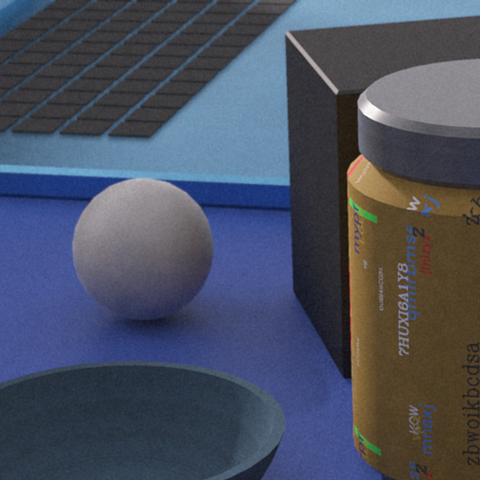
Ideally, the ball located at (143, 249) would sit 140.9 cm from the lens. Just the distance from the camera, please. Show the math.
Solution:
Real size ~ 4.2 cm
Edges: (72, 249), (213, 249)
Size in the image = 213 - 72 = 141 px
Focal length ~ 2250 px
Distance = focal length * real size / size in the image = 2250 * 4.2 / 141 = 67.0 cm
